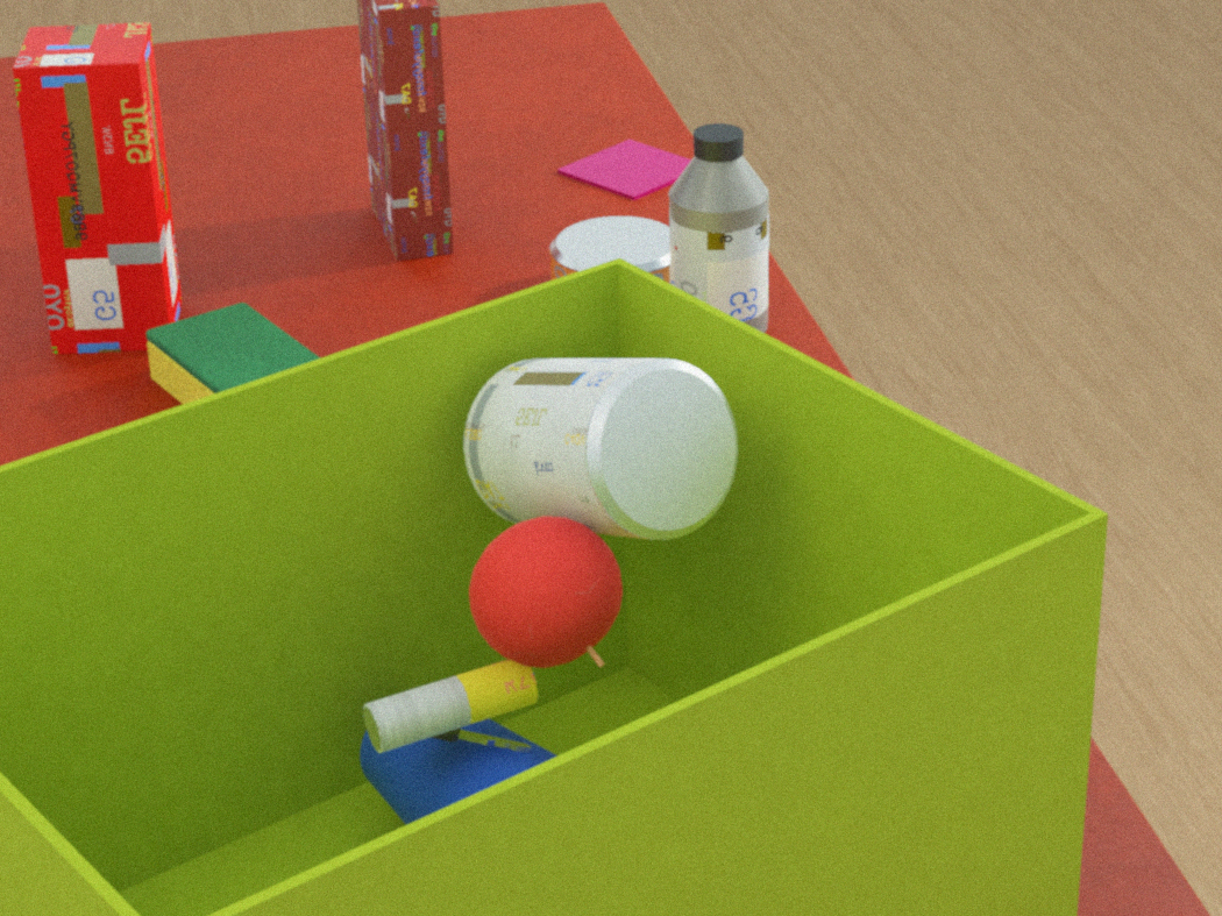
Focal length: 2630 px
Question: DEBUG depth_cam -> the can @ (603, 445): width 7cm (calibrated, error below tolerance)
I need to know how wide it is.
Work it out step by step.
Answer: Physical span ≈ 7.0 cm (as stated)
Answer: 7.0 cm
